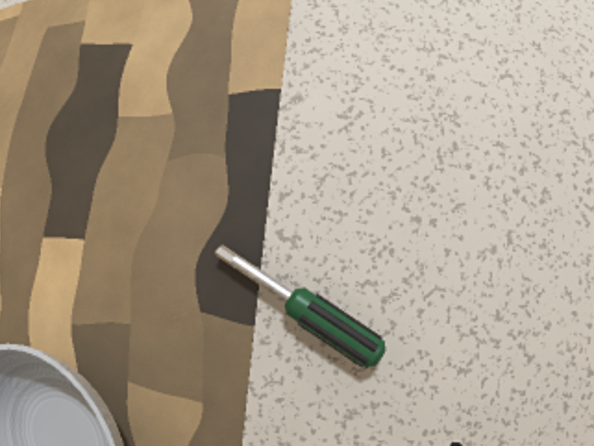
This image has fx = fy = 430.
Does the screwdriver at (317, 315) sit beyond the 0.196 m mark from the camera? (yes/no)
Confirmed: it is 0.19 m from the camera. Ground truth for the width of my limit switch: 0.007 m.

no

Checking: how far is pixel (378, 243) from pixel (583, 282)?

0.116 m

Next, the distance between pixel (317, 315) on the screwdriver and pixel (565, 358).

0.135 m

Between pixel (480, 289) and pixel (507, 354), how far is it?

0.036 m

